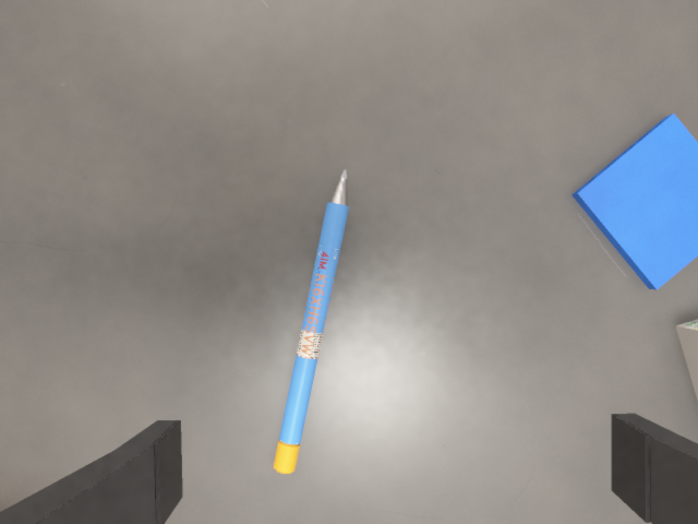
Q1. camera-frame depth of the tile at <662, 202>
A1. 22.8 centimetres

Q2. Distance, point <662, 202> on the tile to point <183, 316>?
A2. 19.9 centimetres

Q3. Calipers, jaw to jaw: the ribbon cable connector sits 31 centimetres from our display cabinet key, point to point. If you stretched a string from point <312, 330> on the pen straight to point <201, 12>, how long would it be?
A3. 13.7 centimetres

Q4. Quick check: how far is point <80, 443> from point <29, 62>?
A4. 15.7 centimetres

